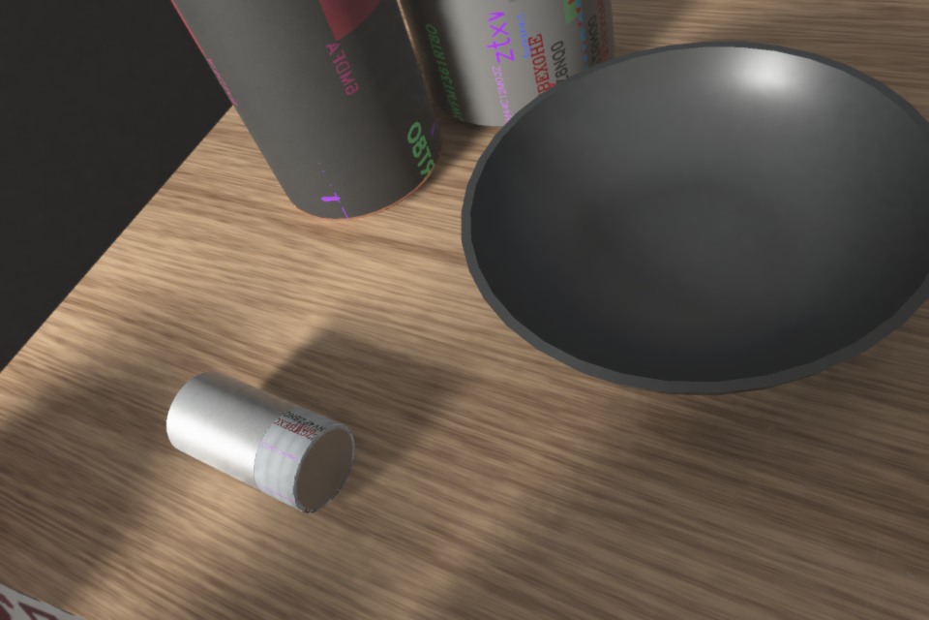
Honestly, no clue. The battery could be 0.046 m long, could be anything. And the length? That's around 0.055 m.
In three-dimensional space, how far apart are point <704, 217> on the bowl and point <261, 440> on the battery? About 0.152 m apart.
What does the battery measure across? Close to 0.025 m.
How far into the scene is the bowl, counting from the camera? Depth: 0.242 m.
